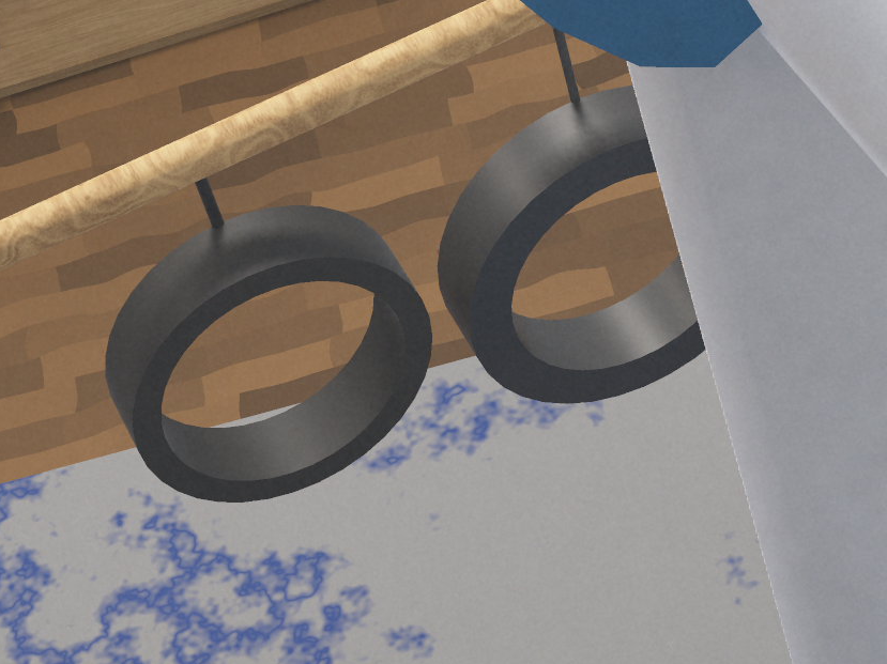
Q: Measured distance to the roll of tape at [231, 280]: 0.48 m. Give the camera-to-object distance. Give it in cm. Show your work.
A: Depth = 48.0 cm (from the question)
There's nothing to calculate: the depth is 48.0 cm.
